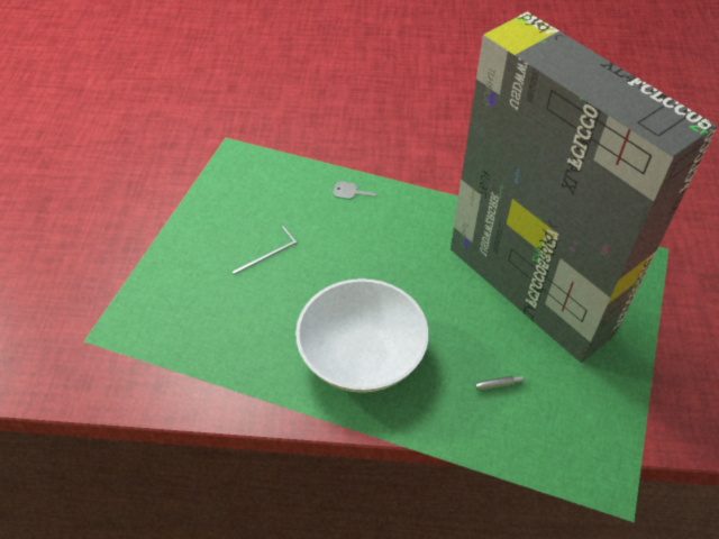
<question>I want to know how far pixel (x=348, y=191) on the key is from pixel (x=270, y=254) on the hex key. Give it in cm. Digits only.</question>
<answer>13.4</answer>
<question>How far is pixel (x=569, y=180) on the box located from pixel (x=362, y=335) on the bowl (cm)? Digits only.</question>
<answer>26.8</answer>
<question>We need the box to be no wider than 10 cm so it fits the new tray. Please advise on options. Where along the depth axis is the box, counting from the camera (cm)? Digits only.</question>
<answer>64.3</answer>
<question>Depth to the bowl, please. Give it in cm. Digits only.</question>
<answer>78.3</answer>
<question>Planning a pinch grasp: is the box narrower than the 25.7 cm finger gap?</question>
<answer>yes</answer>
